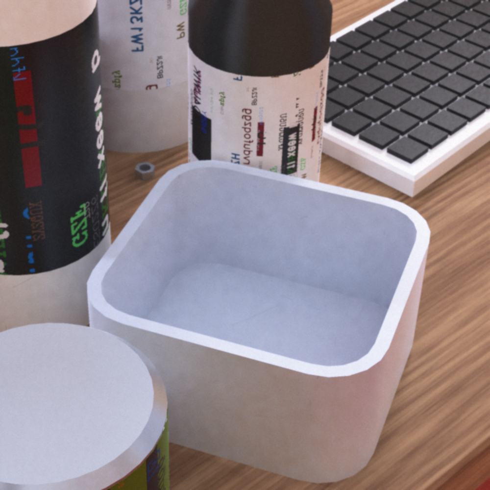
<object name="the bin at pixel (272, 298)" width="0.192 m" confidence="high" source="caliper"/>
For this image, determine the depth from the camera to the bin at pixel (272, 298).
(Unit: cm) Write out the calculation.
True span ~ 19.2 cm (from the question)
Opposite edges: (96, 266), (407, 358)
Span in pixels = sqrt((407 - 96)**2 + (358 - 266)**2) = 324 px
Focal length ~ 1160 px
Depth = focal length * true span / span in pixels = 1160 * 19.2 / 324 = 68.7 cm
